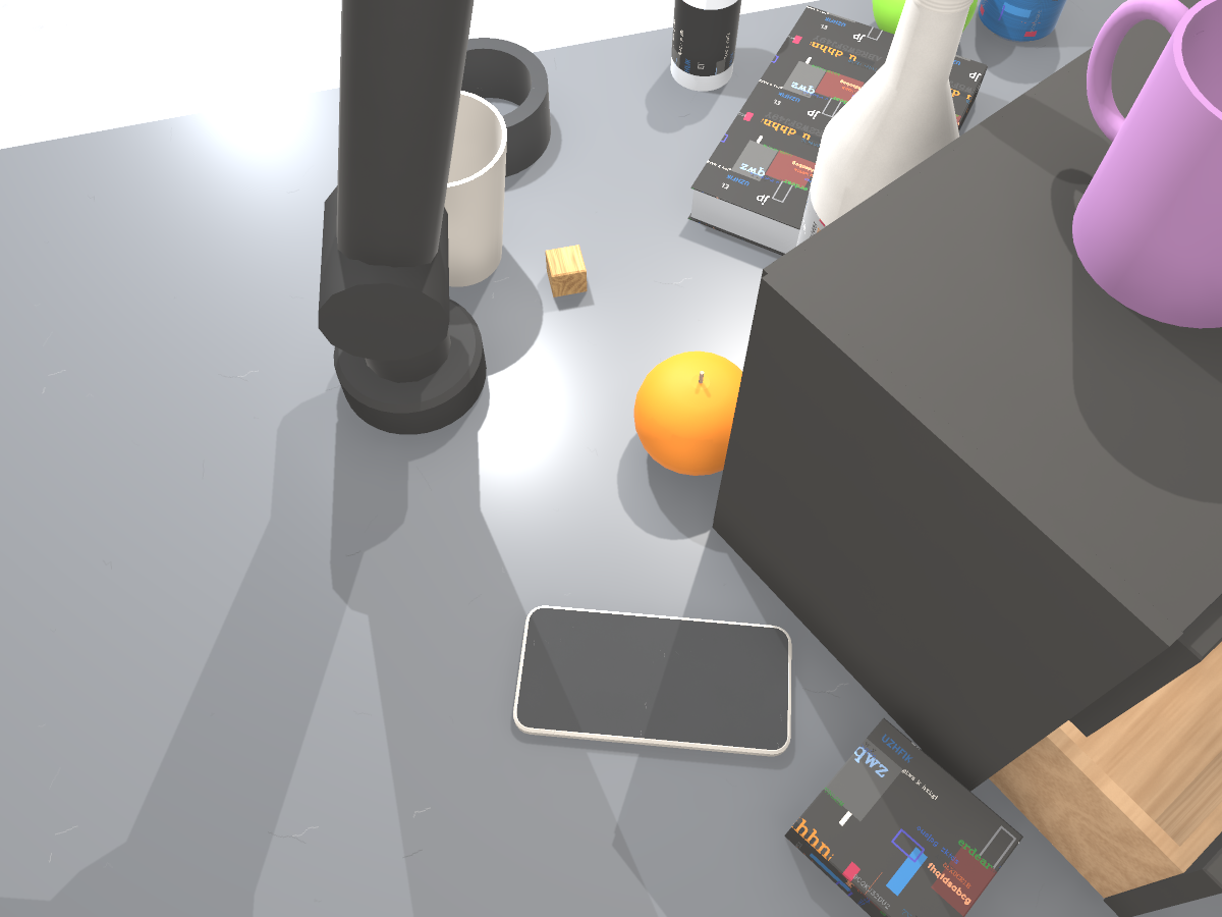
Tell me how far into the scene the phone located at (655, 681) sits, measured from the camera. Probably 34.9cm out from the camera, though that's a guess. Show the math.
Real size ≈ 15.6 cm
Edge pixels: (519, 668), (790, 692)
Size in pixels = √((790 - 519)² + (692 - 668)²) = 272 px
Focal length ≈ 1070 px
Distance = focal length · real size / size in pixels = 1070 · 15.6 / 272 = 61.4 cm
